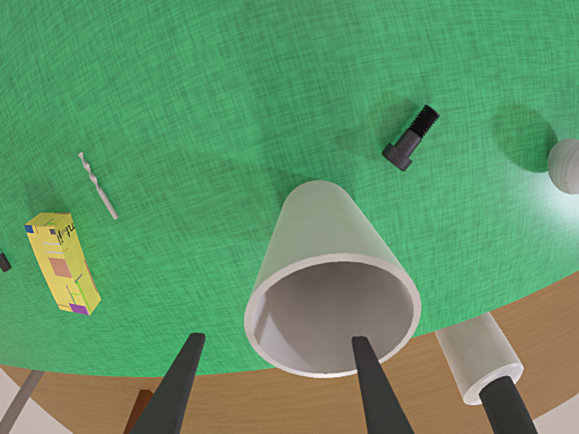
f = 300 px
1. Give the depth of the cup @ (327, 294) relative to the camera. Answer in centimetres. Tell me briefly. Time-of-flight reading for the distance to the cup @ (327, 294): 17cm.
The depth of the cup @ (327, 294) is 17 centimetres.
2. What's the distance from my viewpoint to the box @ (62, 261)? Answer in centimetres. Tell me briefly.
The z-distance from the camera to the box @ (62, 261) is 20 centimetres.
